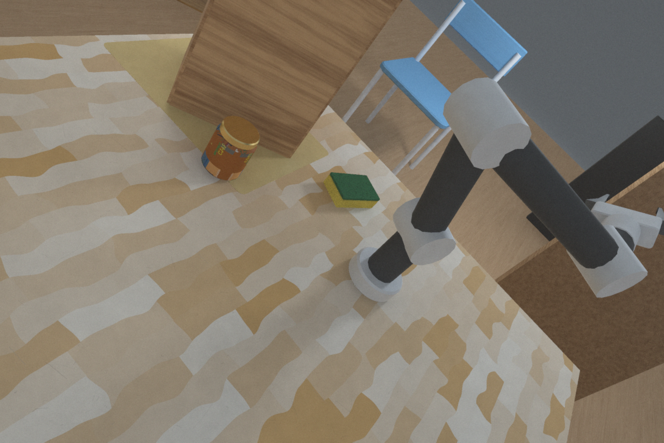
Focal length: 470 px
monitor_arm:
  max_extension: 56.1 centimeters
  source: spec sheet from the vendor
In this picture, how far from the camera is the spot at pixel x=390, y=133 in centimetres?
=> 288.5
